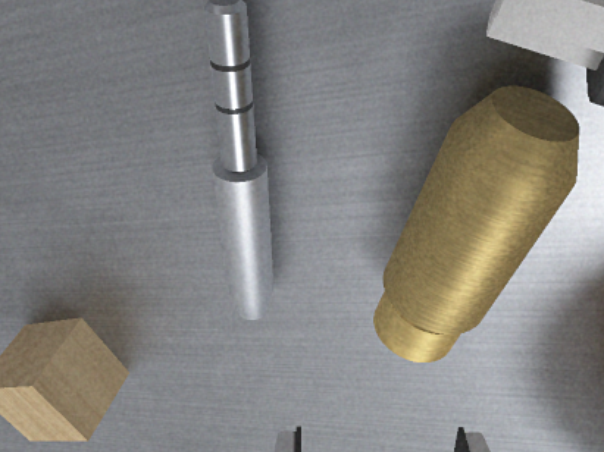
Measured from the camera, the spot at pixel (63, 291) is 16.8 centimetres away.
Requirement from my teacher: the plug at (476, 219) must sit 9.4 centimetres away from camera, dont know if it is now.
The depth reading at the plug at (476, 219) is 9.1 centimetres.
